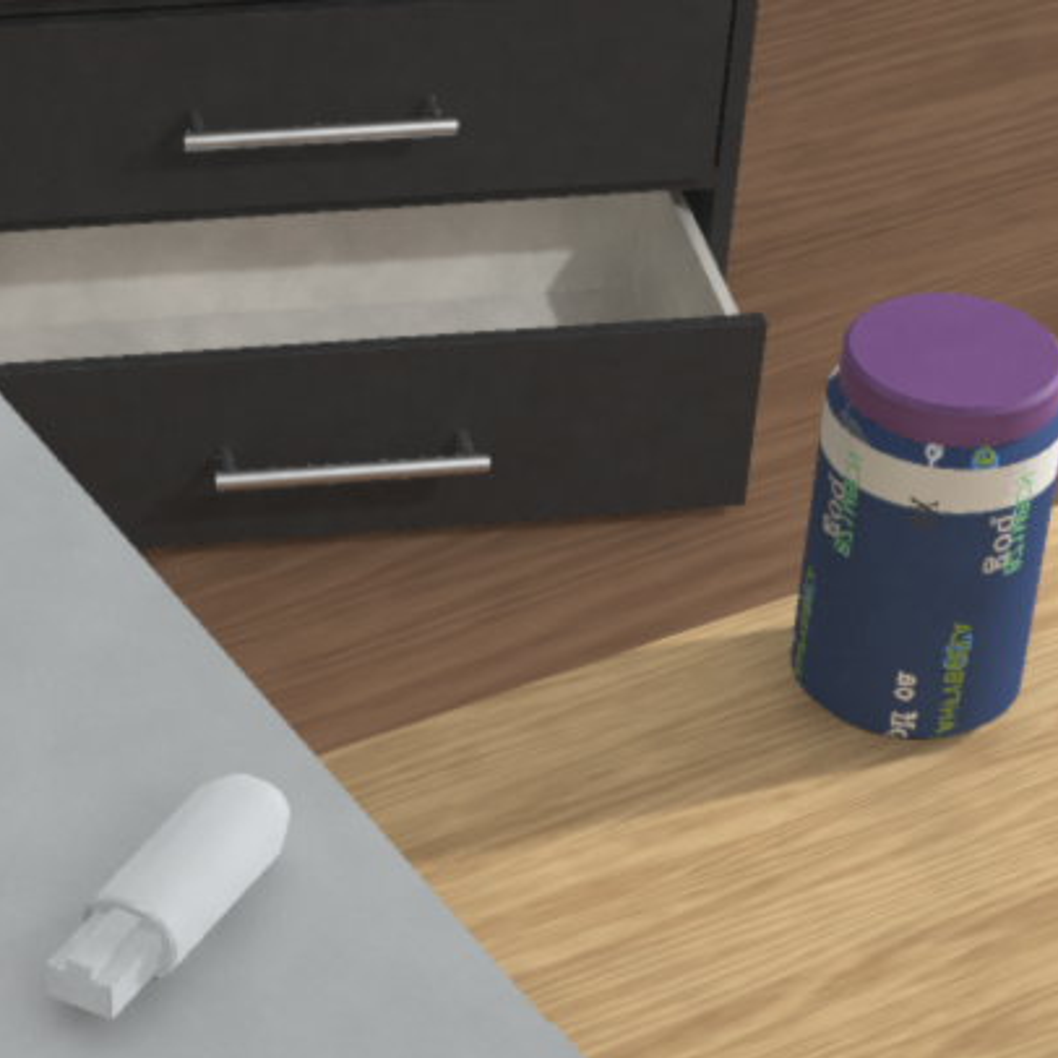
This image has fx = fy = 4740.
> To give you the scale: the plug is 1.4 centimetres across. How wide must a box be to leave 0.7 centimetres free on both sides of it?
That comes to 2.8 centimetres.
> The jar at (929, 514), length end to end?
11.9 centimetres end to end.
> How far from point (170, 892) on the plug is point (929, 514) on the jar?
65.5 centimetres
